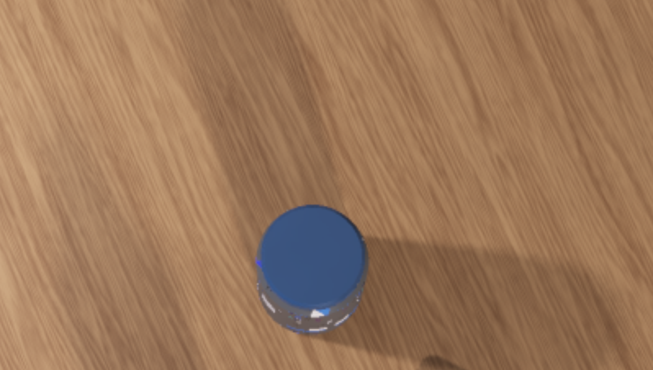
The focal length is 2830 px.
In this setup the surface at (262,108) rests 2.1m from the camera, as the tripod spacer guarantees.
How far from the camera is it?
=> 2.1m.
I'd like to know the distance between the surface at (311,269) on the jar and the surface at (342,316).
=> Approx. 0.1m.
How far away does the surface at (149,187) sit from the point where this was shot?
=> Approx. 2.1m.
